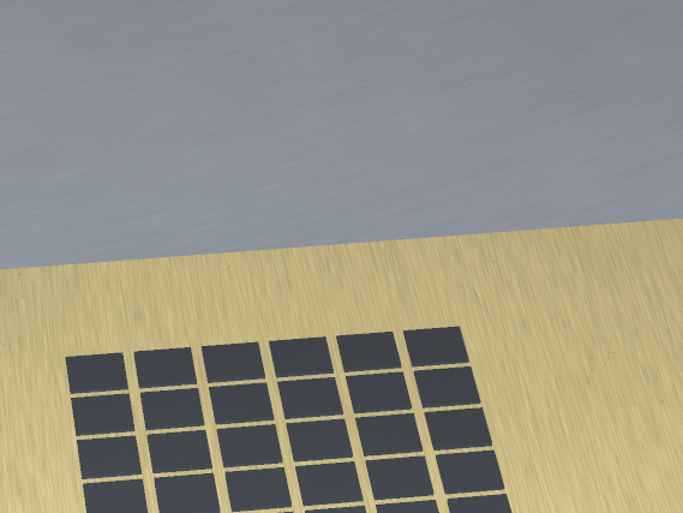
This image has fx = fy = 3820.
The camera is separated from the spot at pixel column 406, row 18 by 123.3 centimetres.
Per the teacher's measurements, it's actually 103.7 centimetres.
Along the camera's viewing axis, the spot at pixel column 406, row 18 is 103.7 centimetres out.
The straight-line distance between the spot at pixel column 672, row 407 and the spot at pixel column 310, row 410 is 8.3 centimetres.
